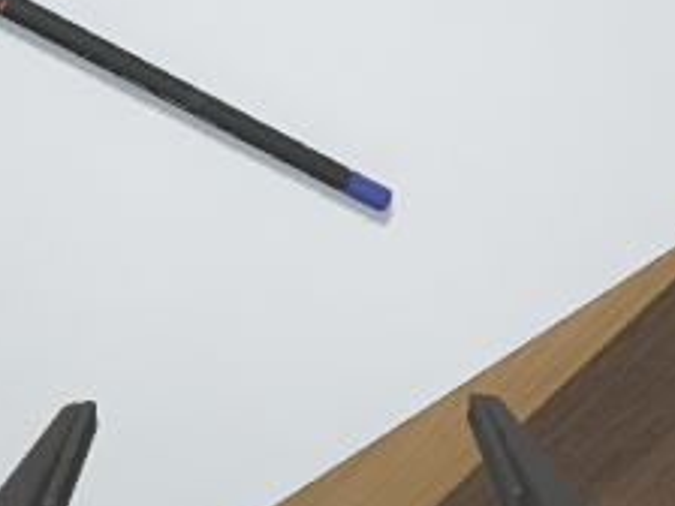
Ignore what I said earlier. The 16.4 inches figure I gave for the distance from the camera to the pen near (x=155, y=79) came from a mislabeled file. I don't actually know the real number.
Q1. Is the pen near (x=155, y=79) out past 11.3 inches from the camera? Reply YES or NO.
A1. NO.

